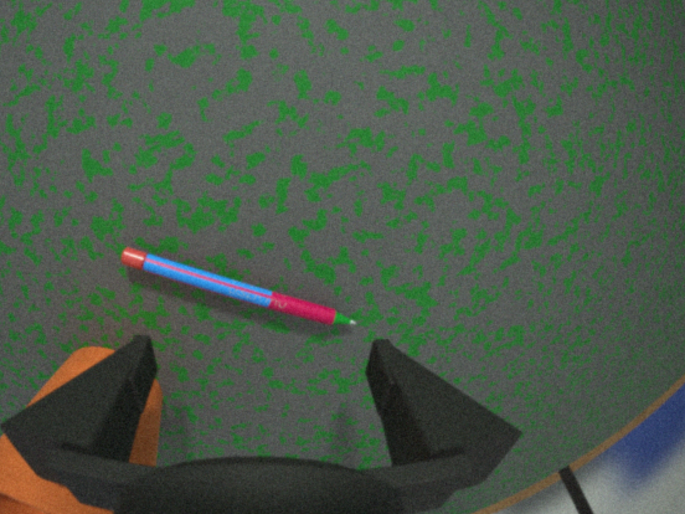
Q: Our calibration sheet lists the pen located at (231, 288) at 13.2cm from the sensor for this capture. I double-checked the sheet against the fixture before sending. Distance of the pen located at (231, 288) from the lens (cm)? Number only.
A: 13.2
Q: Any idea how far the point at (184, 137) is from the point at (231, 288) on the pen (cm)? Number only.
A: 6.2
